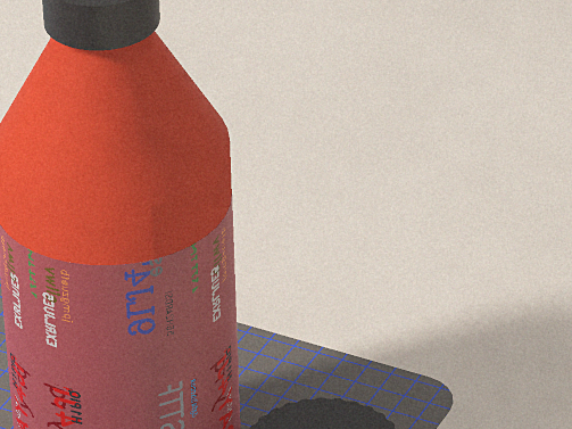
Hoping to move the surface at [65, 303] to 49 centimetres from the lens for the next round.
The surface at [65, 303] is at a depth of 83.4 centimetres.
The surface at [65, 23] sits 80.6 centimetres from the camera.
